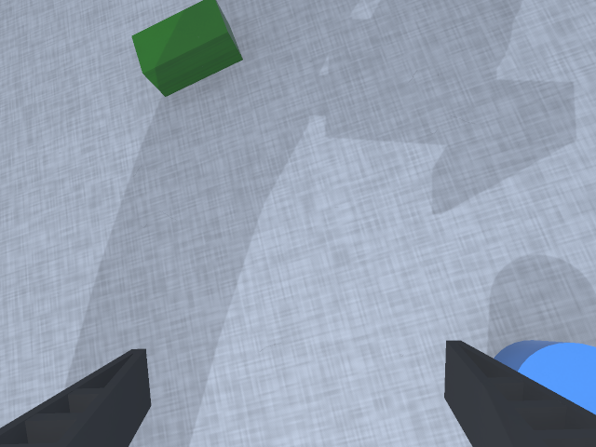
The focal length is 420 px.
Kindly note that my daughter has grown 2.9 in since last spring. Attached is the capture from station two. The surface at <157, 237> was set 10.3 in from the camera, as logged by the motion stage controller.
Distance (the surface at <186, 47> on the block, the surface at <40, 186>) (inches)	5.6
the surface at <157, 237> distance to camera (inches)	10.3
